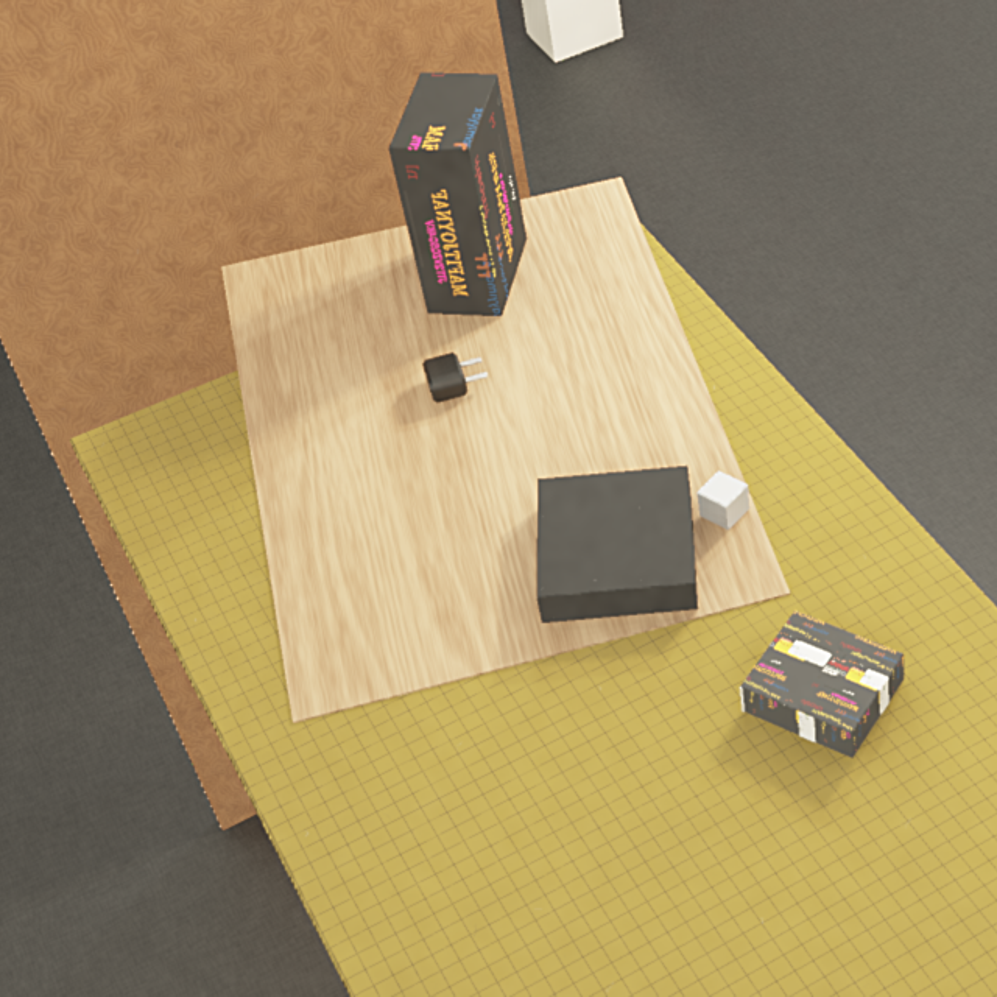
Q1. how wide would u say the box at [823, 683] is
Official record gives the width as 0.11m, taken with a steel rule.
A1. 0.11m

